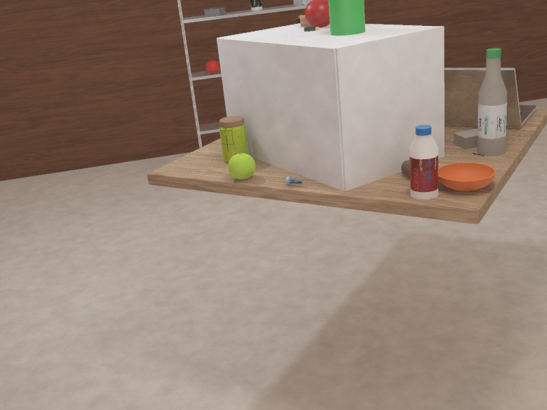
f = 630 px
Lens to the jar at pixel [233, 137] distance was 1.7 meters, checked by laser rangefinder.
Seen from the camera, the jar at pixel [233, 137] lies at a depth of 1.7 meters.
